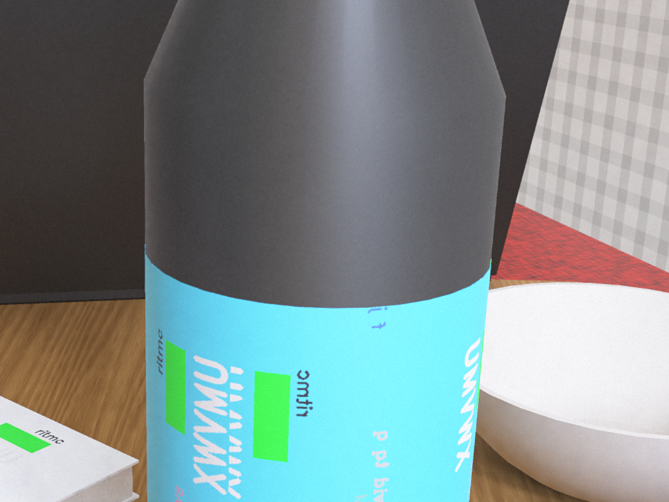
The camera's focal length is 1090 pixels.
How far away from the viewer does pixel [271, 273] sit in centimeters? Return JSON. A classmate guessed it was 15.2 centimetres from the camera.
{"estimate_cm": 20.5}
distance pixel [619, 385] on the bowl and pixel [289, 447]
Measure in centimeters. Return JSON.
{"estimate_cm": 32.9}
